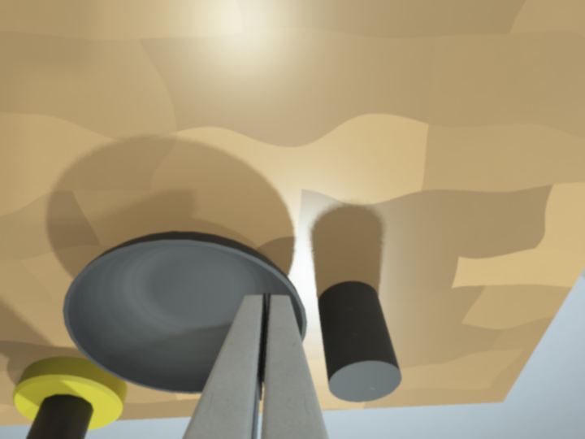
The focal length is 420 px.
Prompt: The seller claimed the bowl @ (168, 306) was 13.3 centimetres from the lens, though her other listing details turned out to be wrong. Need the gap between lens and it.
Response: 31.5 centimetres.

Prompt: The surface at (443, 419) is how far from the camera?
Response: 199.2 centimetres.

